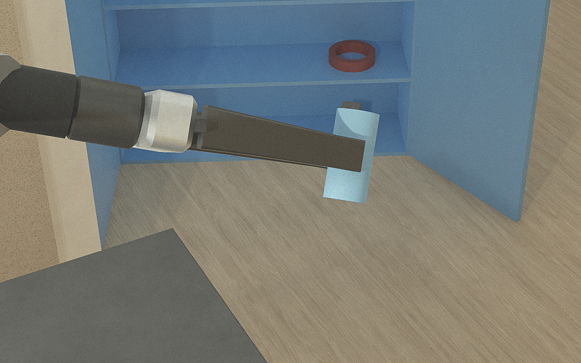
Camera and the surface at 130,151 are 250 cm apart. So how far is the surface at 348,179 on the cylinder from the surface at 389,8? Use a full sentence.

The 3D distance between the surface at 348,179 on the cylinder and the surface at 389,8 comes to 174.4 cm.

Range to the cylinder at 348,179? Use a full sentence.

The distance from the camera to the cylinder at 348,179 is 76.8 cm.

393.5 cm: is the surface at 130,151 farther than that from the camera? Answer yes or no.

no

